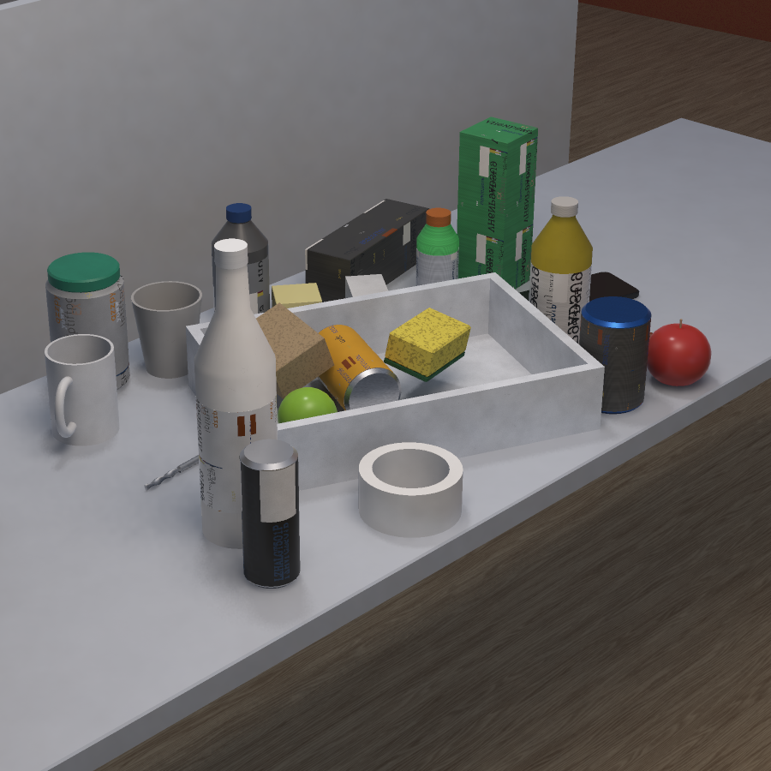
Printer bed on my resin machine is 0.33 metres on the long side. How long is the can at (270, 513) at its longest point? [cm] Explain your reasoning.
Distance ≈ 161.4 cm
Opposite edges: (268, 439), (271, 587)
Size in pixels = sqrt((271 - 268)^2 + (587 - 439)^2) = 148 px
Focal length ≈ 1760 px
Actual size = distance * size in pixels / focal length = 161.4 * 148 / 1760 = 13.6 cm
